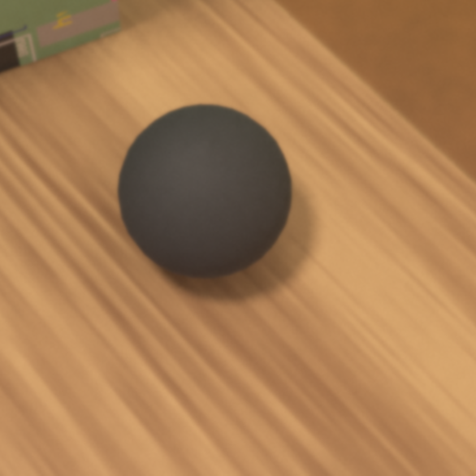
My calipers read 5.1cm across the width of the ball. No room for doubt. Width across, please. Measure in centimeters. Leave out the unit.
5.1
